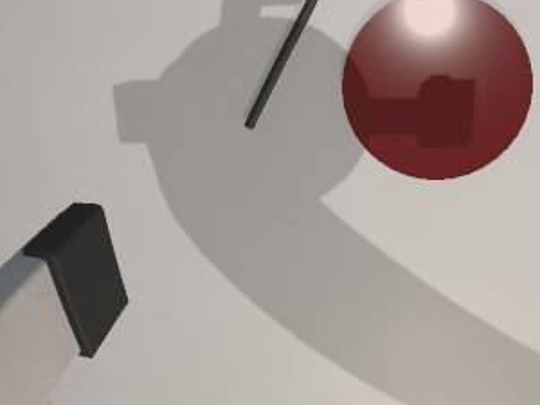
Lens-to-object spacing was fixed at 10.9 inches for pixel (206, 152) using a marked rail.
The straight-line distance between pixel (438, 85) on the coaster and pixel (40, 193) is 10.8 inches.
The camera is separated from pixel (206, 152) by 10.9 inches.
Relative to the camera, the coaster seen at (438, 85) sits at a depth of 9 inches.
